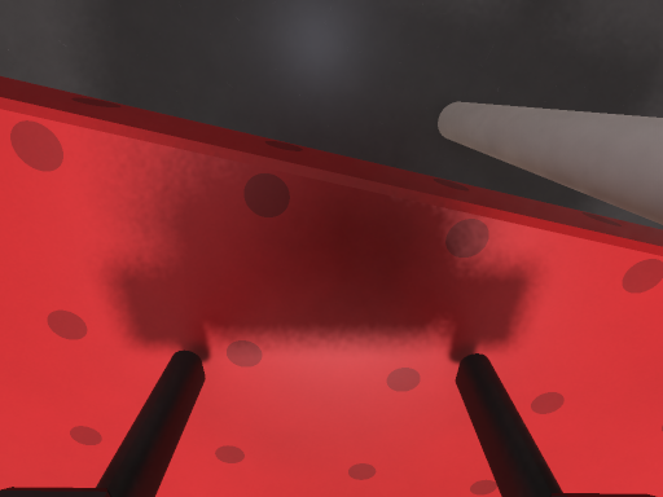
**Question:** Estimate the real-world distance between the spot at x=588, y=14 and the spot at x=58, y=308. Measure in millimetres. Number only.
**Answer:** 1059

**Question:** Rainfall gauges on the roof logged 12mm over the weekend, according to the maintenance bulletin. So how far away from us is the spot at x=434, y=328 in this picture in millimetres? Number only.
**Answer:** 93

